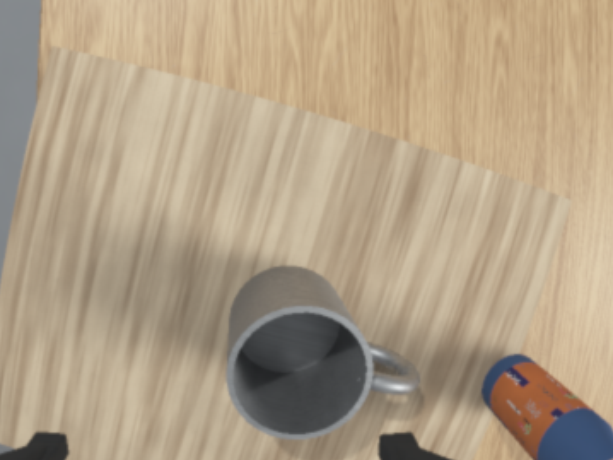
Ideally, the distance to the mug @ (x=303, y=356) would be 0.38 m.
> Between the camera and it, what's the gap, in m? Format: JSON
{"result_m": 0.332}
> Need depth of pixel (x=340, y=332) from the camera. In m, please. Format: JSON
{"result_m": 0.326}
